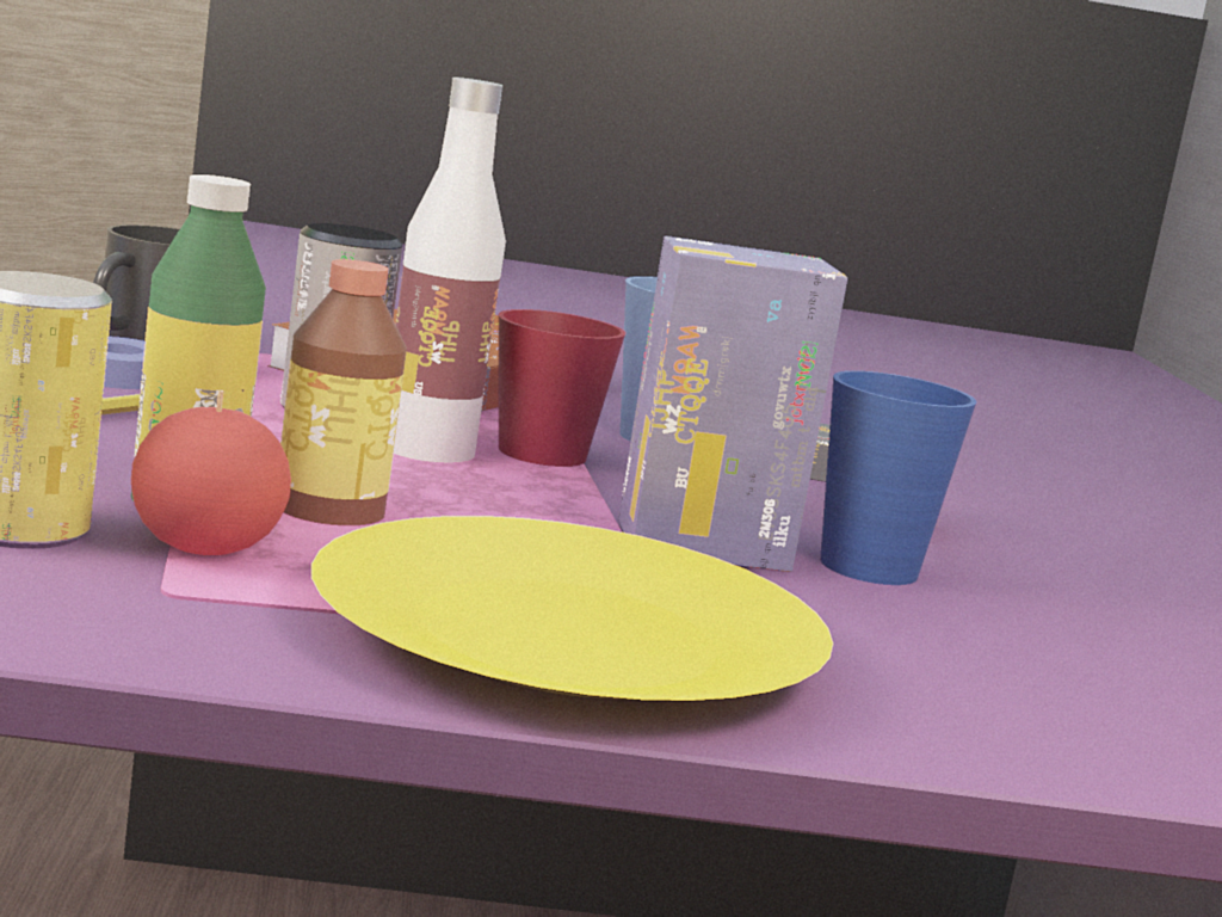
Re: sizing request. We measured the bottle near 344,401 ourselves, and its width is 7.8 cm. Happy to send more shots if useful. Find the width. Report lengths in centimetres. 7.8
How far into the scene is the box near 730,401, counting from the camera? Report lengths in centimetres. 131.9
